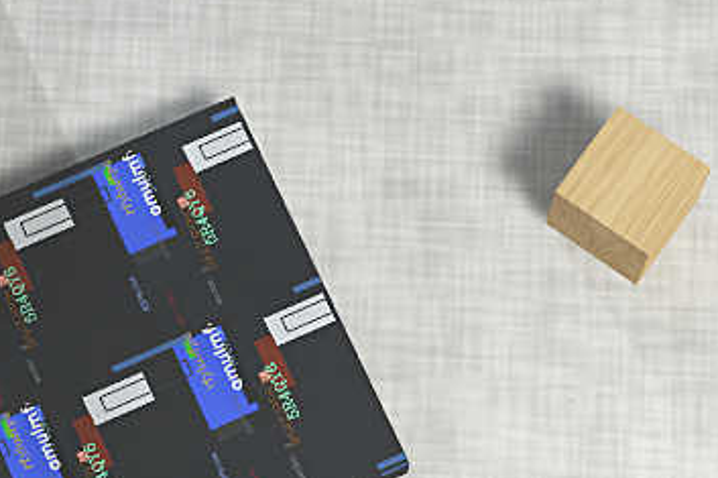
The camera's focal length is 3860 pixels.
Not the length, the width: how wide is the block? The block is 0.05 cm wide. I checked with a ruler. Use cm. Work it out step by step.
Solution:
0.05 cm can't be right, so I'll go by the picture.
Distance ≈ 154.0 cm
Edges: (577, 159), (675, 229)
Size in pixels = sqrt((675 - 577)^2 + (229 - 159)^2) = 120 px
Real size = distance * size in pixels / focal length = 154.0 * 120 / 3860 = 4.8 cm
